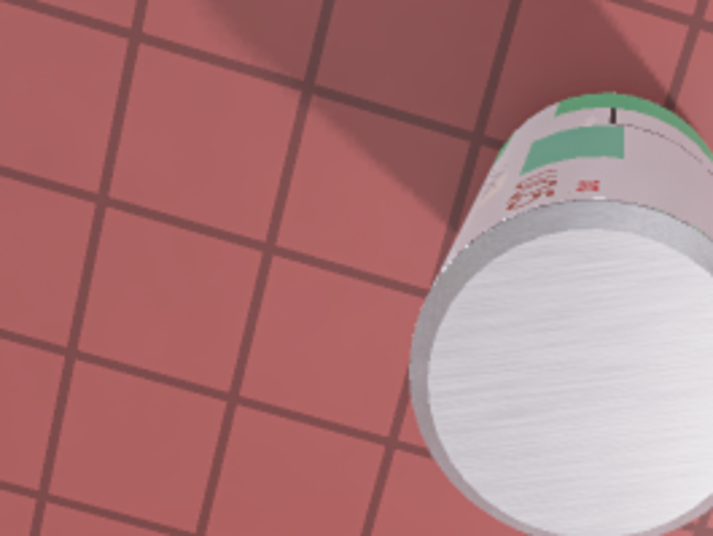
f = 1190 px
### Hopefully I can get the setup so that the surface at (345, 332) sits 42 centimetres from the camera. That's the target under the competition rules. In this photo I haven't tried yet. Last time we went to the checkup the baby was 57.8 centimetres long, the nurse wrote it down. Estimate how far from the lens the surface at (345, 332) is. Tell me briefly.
I'd estimate 34.5 centimetres.

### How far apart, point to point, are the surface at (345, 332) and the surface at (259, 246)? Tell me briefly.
It comes to 3.4 centimetres.

